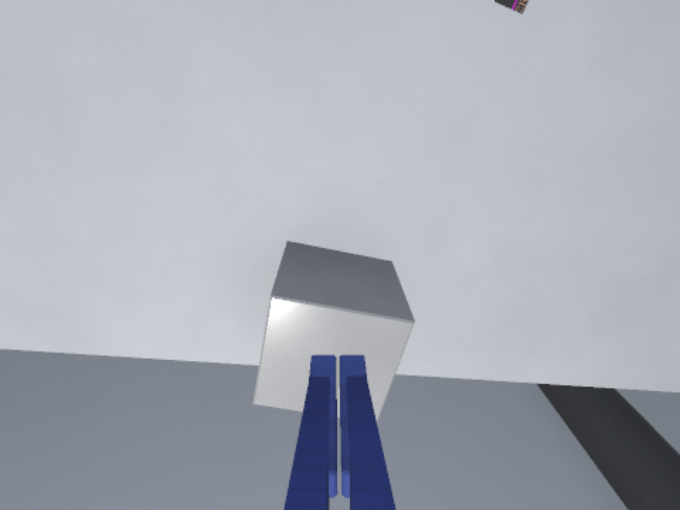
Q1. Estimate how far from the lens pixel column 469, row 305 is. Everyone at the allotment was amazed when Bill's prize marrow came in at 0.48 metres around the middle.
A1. 0.161 metres

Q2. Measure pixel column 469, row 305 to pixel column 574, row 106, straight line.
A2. 0.087 metres

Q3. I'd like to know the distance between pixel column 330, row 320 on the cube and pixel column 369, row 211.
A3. 0.053 metres

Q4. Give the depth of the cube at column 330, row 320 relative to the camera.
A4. 0.108 metres

